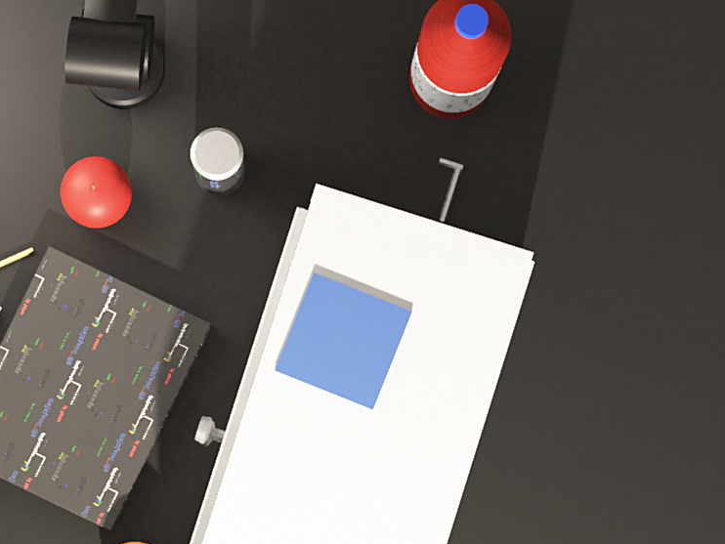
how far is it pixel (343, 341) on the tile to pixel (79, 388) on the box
0.33 m
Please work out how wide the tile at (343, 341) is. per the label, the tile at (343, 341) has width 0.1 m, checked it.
0.1 m
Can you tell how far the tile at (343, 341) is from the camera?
2.44 m
